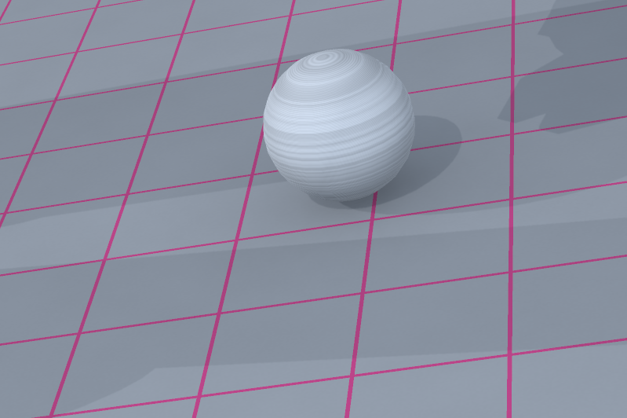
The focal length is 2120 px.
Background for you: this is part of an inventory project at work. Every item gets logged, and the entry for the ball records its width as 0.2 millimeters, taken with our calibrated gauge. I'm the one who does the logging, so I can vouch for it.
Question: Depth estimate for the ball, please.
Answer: 535 millimeters

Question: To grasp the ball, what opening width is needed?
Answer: It looks closer to 39 millimeters, so I'd double-check that 0.2 millimeters.

